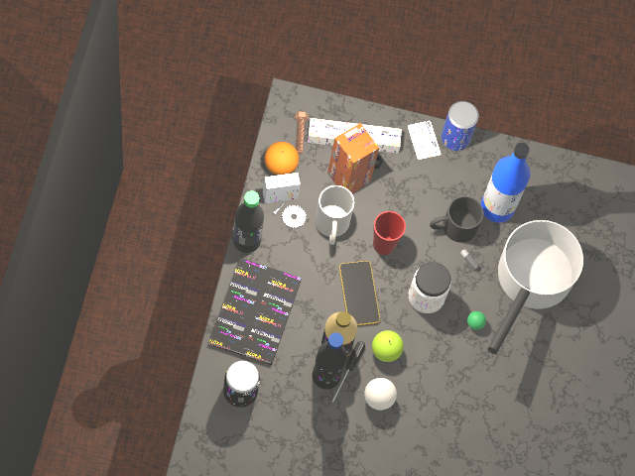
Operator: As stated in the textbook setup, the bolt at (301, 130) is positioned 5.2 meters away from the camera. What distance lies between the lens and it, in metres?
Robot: 5.2 meters.
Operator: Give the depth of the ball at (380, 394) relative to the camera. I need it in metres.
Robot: 4.88 meters.
